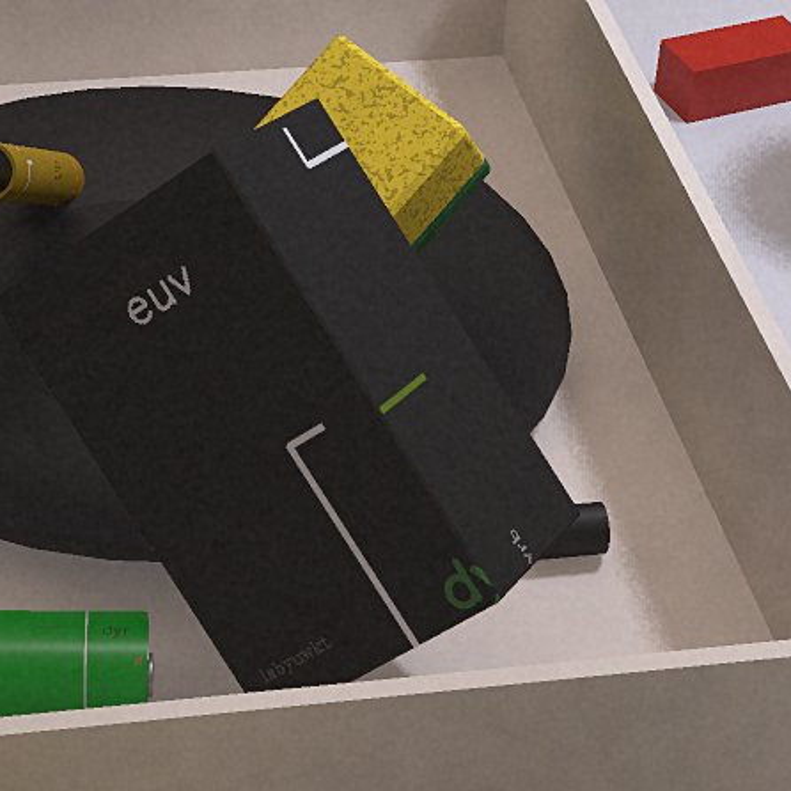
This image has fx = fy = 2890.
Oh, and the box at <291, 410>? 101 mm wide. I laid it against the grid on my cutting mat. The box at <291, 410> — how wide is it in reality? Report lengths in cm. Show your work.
Real size = 10.1 cm (your figure)
So the width is 10.1 cm.
